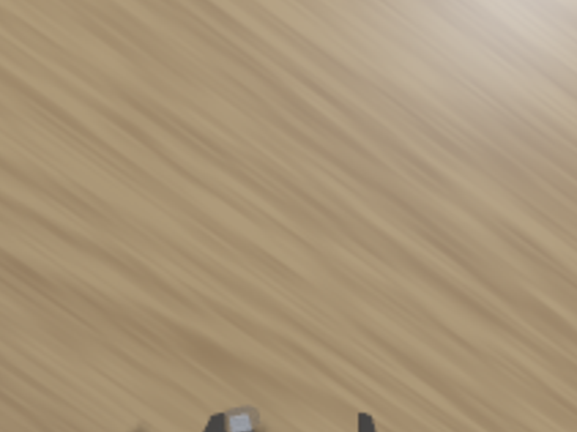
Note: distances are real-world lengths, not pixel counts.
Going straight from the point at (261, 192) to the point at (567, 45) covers 83 millimetres.
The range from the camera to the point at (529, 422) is 223 millimetres.
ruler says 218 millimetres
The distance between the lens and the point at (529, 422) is 218 millimetres.
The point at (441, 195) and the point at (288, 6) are 57 millimetres apart.
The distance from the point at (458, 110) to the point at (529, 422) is 77 millimetres.
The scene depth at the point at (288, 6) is 208 millimetres.
